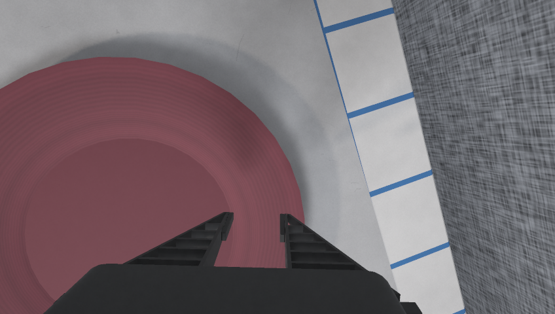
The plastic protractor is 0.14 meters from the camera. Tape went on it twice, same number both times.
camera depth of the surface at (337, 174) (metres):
0.224
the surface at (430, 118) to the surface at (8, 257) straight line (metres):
0.746
